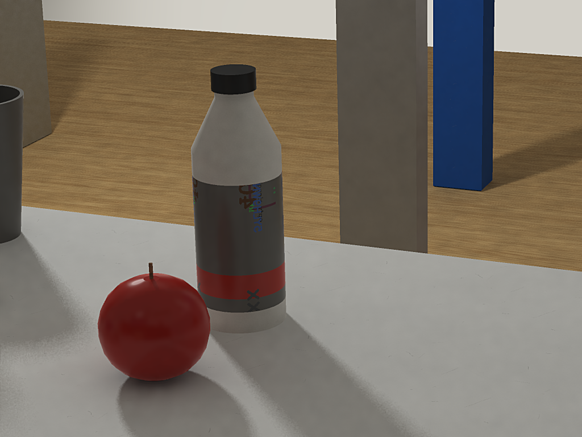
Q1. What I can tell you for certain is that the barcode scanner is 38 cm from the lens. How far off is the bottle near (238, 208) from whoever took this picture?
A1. 110.7 cm

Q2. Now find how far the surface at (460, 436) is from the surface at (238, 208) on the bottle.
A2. 22.7 cm

